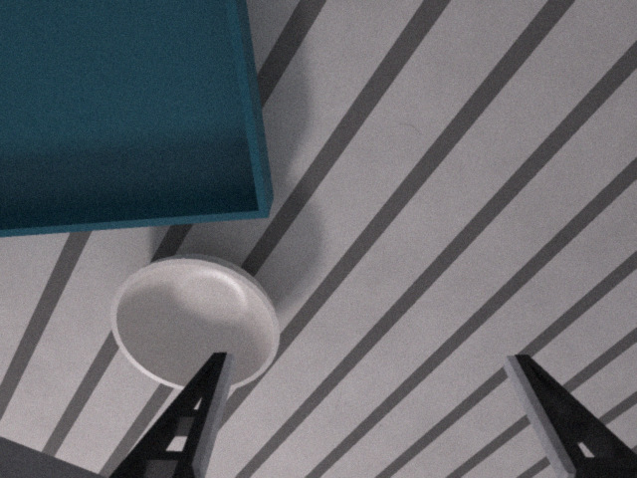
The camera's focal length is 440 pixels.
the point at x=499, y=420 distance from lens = 29 cm
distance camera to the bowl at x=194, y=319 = 25 cm
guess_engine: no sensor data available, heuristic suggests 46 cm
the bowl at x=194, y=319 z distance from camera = 25 cm
